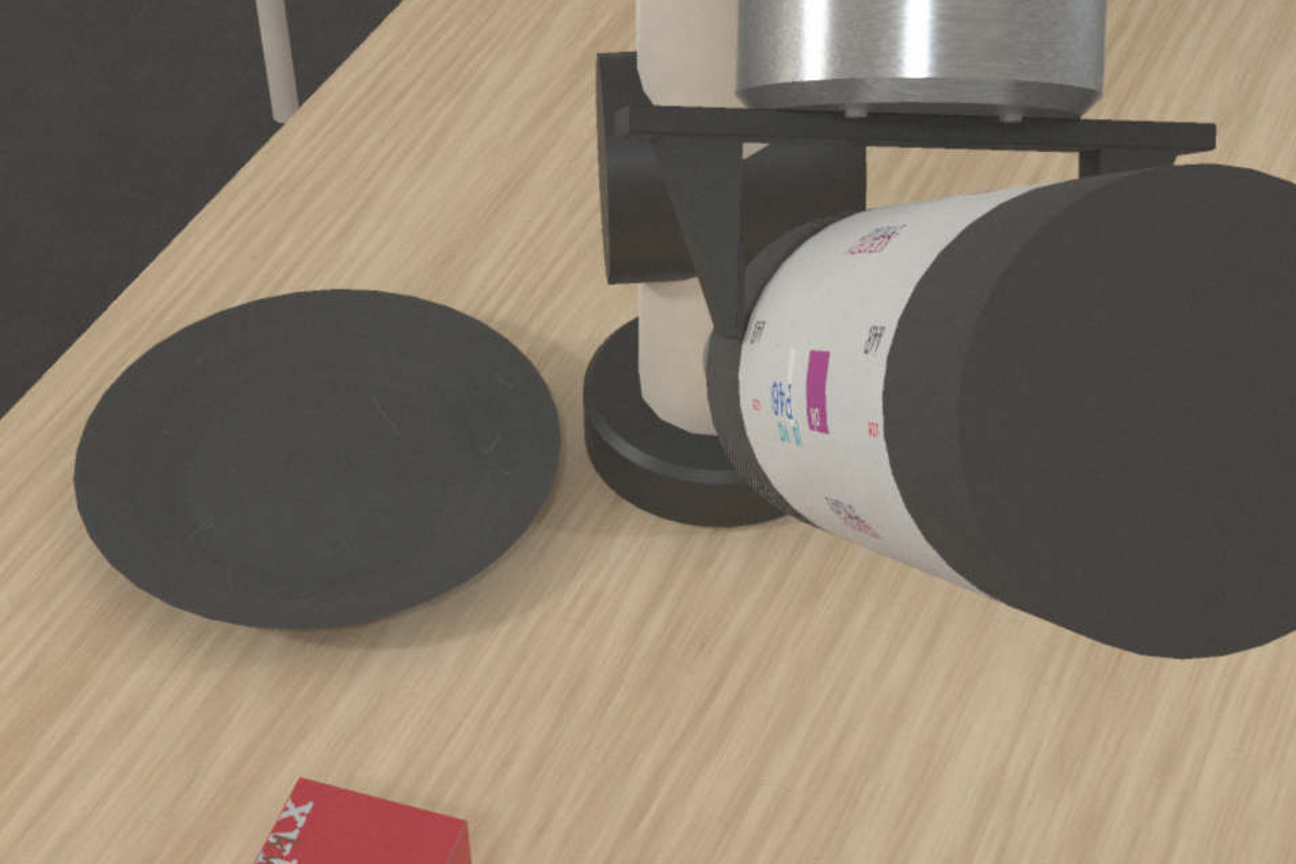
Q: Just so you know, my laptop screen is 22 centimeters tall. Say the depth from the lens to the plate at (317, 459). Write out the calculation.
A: Real span ≈ 21.7 cm
Edges: (73, 479), (561, 438)
Apparent span = √((561 - 73)² + (479 - 438)²) = 490 px
Focal length ≈ 2190 px
Distance from the camera = focal length · real span / apparent span = 2190 · 21.7 / 490 = 97.0 cm
